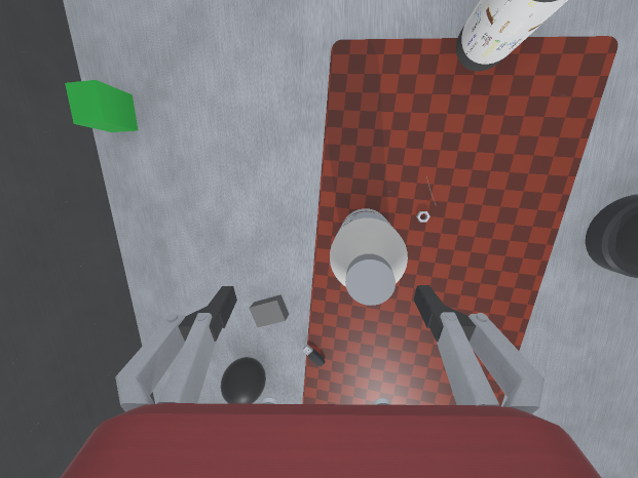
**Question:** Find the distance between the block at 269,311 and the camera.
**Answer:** about 34 centimeters

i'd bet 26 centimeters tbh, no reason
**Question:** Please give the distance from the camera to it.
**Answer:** about 34 centimeters

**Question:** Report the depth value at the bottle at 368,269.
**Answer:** about 14 centimeters

